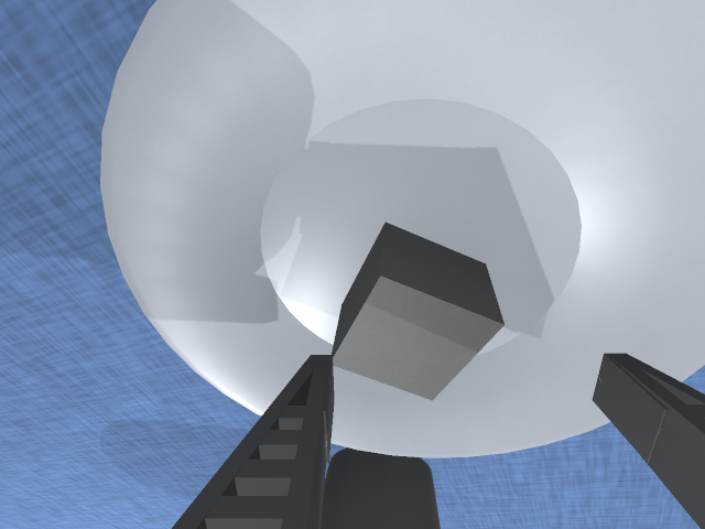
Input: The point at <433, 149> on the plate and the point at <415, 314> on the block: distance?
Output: approx 0.038 m
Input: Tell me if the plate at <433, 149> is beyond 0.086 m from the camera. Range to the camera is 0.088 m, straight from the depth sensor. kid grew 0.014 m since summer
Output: Yes.
